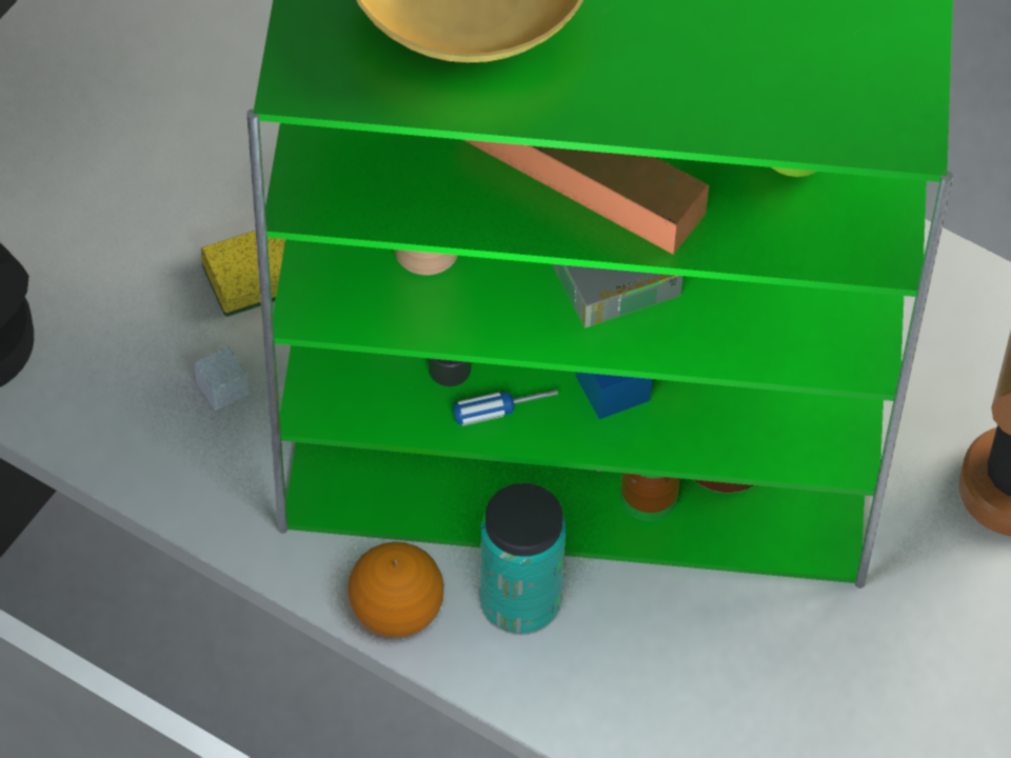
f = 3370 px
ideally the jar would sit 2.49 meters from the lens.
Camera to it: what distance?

2.83 meters

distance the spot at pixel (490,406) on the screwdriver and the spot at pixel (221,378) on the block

0.3 meters

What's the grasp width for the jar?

0.07 meters

